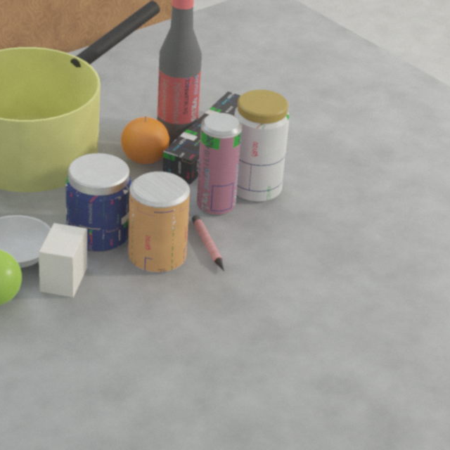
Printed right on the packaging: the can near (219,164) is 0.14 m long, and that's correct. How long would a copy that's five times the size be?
0.7 m
